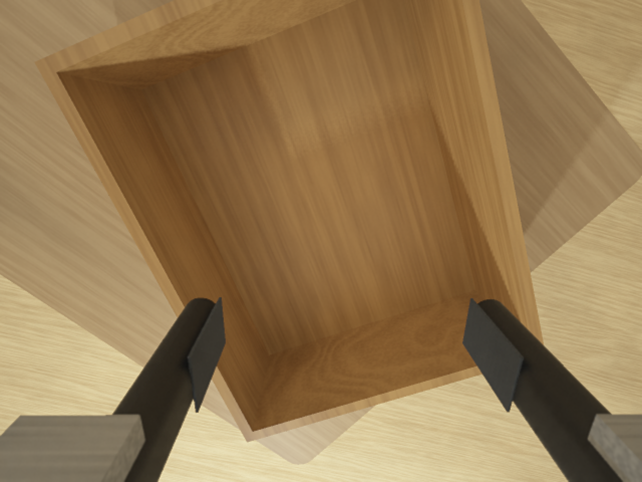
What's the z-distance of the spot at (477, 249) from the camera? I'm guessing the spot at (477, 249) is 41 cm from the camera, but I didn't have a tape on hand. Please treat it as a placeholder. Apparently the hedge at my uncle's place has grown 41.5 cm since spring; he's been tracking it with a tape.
It's roughly 25.7 cm from the lens.
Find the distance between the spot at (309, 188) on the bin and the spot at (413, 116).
9.4 cm or so.
